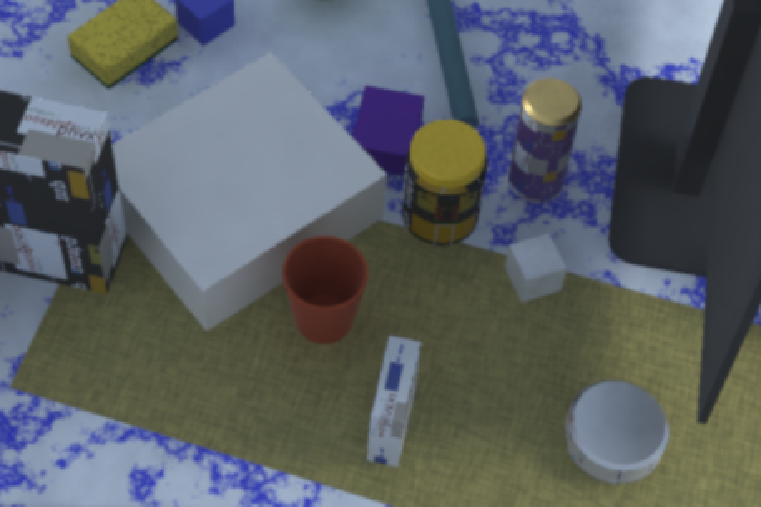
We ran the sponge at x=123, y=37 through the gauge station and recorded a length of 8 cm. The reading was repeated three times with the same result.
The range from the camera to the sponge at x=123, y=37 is 131 cm.
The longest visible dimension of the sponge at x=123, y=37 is 8 cm.
